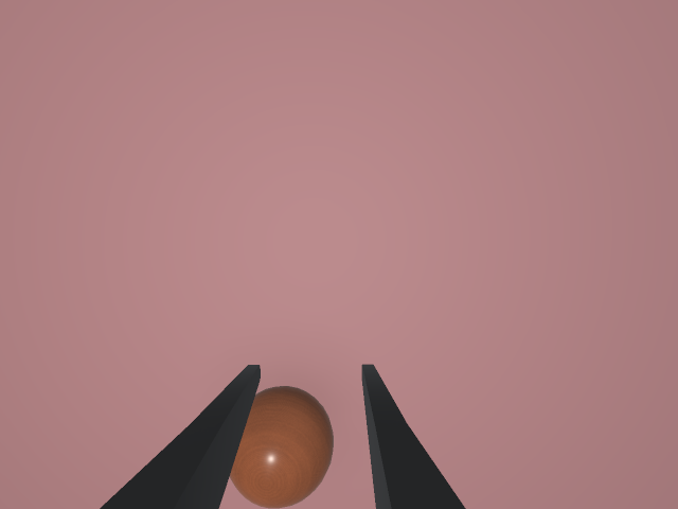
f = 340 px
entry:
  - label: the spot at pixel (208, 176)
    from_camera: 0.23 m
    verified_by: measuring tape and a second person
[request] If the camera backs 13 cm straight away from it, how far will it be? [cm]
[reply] It works out to 36 cm.
